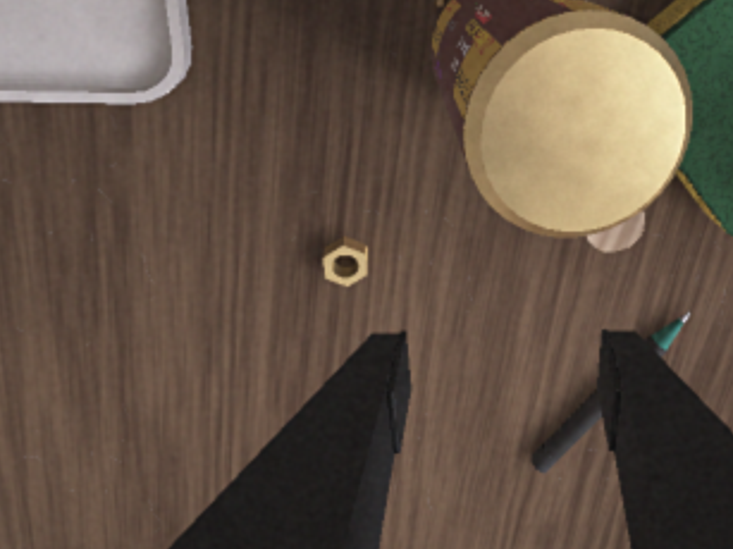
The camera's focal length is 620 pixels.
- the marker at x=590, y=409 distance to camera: 0.35 metres.
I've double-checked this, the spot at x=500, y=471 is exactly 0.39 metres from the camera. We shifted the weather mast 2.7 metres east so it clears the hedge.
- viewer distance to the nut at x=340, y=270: 0.31 metres.
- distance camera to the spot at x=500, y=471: 0.39 metres.
